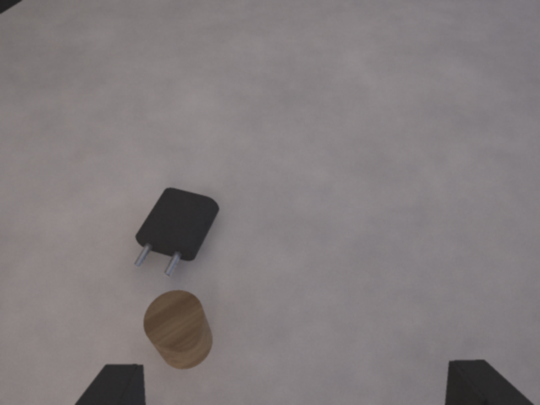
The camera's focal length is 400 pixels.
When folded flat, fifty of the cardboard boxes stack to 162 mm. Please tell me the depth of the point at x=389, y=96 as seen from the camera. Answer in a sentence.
The distance from the camera to the point at x=389, y=96 is 333 mm.
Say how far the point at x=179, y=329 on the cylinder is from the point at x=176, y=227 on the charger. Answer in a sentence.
From the point at x=179, y=329 on the cylinder to the point at x=176, y=227 on the charger it is 69 mm.
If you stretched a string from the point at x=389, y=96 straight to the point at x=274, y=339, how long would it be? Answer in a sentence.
The point at x=389, y=96 and the point at x=274, y=339 are 226 mm apart.
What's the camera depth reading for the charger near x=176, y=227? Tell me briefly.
The depth at the charger near x=176, y=227 is 232 mm.
